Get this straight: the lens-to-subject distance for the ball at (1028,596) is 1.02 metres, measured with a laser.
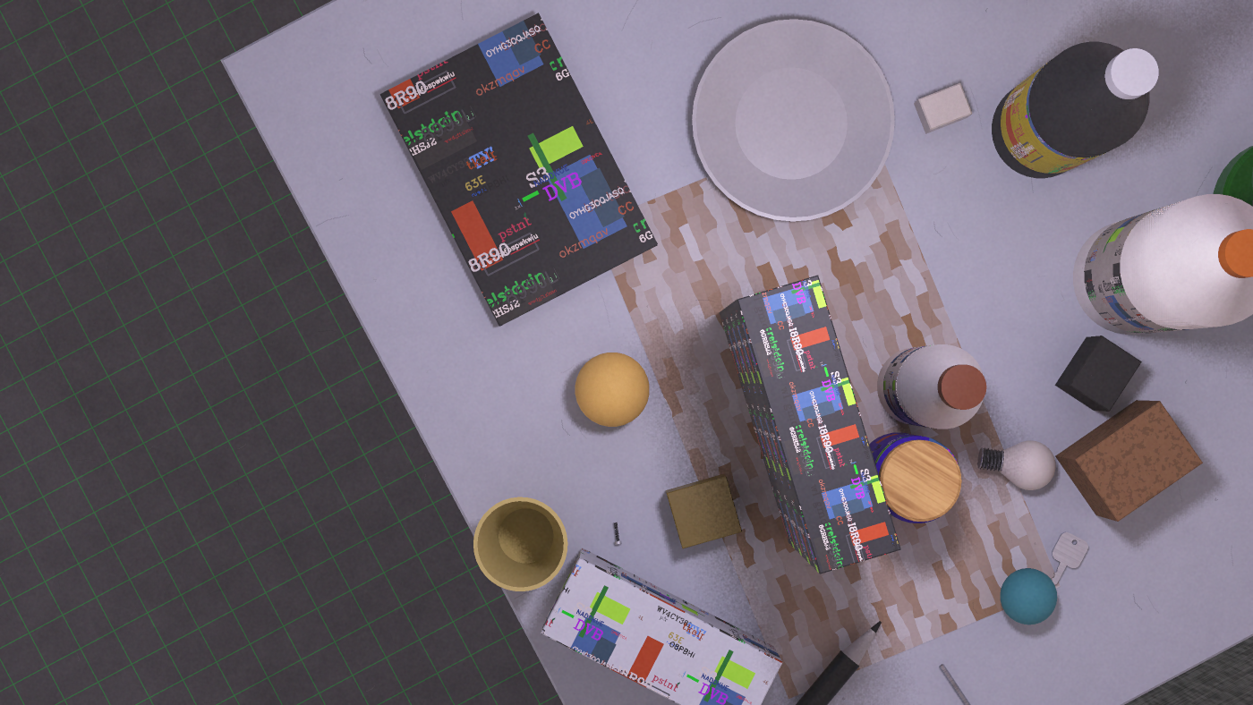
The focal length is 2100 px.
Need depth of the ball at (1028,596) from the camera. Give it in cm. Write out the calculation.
Depth = 102.0 cm (given)
There's nothing to calculate: the depth is 102.0 cm.
